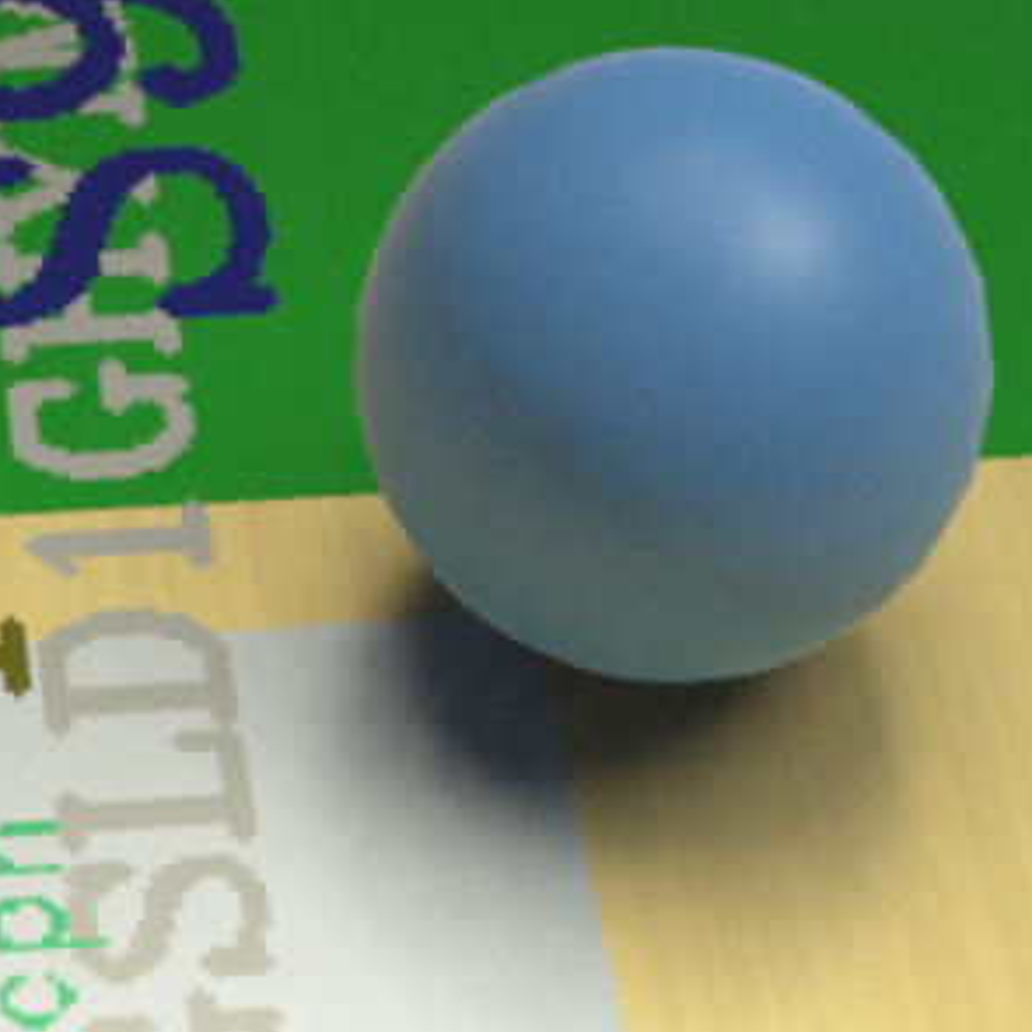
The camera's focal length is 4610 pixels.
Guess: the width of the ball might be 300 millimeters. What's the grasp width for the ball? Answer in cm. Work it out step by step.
Depth: about 30.4 cm
Opposite edges: (358, 365), (991, 365)
Size in the image = 991 - 358 = 633 px
Actual size = depth * size in the image / focal length = 30.4 * 633 / 4610 = 4.2 cm
